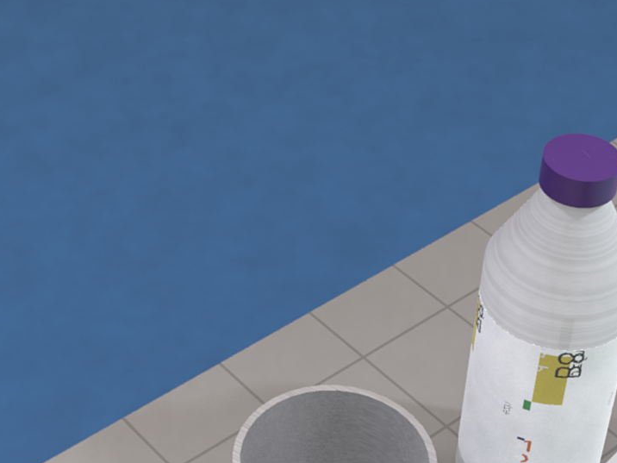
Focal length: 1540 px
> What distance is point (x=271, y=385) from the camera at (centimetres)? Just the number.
74.2
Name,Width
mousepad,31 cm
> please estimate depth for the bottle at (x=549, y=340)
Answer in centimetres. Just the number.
61.1
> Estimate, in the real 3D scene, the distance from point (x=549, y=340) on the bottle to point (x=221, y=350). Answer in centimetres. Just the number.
104.4
